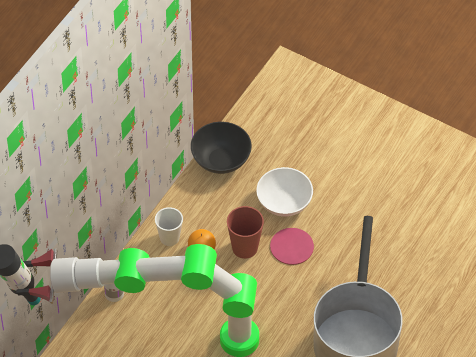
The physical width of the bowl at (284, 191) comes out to 0.13 meters.
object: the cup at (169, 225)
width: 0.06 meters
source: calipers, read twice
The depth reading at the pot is 5.27 meters.
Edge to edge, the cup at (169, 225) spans 0.06 meters.
